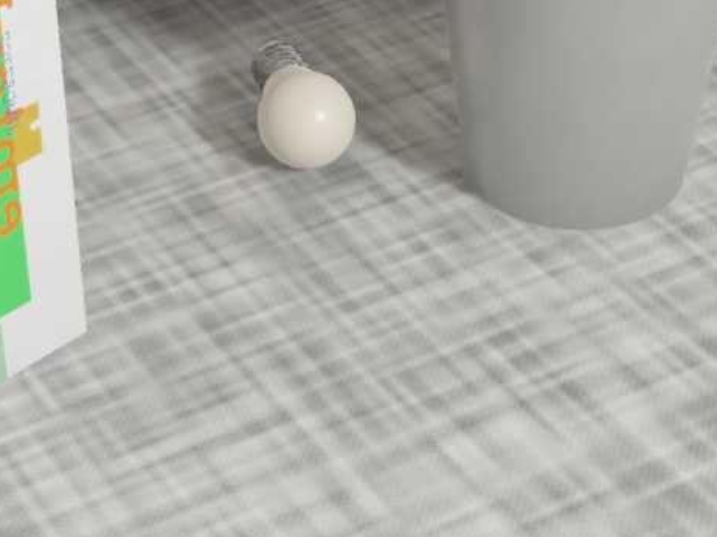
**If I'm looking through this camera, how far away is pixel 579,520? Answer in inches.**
Pixel 579,520 sits about 17.9 inches away.

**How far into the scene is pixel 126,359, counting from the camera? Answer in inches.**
Close to 19.6 inches.

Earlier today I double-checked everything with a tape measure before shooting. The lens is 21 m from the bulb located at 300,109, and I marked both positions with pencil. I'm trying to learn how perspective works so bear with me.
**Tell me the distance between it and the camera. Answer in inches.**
21 m can't be right. It looks like about 21.4 inches.

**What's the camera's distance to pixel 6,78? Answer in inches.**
It's about 17.8 inches away.

